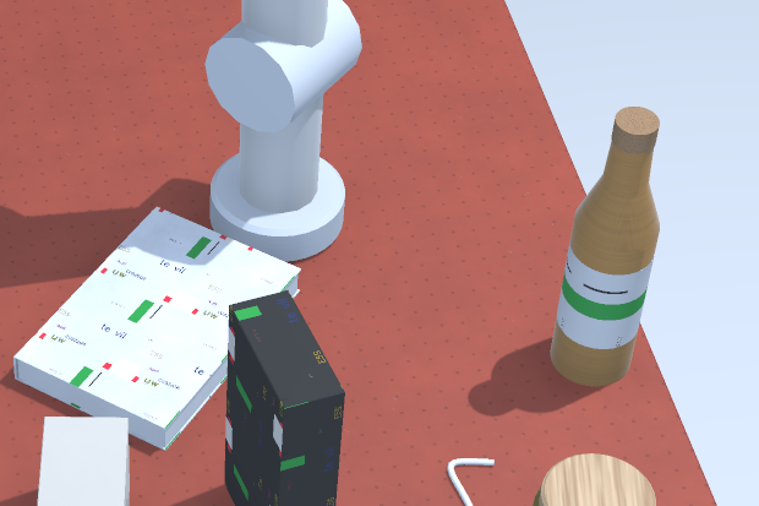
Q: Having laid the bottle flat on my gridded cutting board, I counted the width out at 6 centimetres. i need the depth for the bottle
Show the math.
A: True span = 6.0 cm (as stated)
Opposite edges: (570, 238), (654, 253)
Apparent span = sqrt((654 - 570)^2 + (253 - 238)^2) = 85 px
Focal length: about 2140 px
Distance from the camera = focal length * true span / apparent span = 2140 * 6.0 / 85 = 151.1 cm
